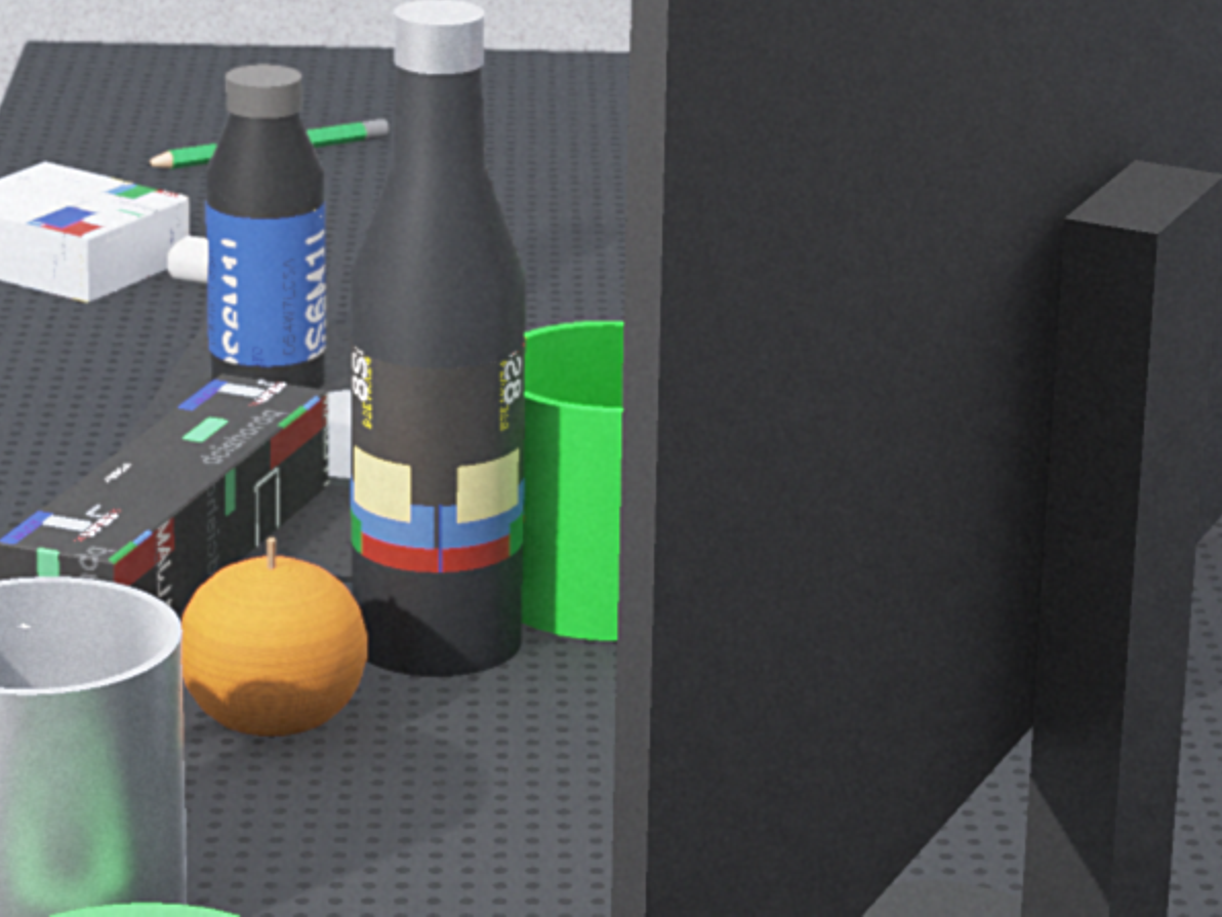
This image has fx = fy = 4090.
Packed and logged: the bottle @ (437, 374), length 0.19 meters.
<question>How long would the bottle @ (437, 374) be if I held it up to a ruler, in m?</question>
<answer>0.19 meters.</answer>
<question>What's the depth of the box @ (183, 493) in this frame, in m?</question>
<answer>1.18 meters.</answer>
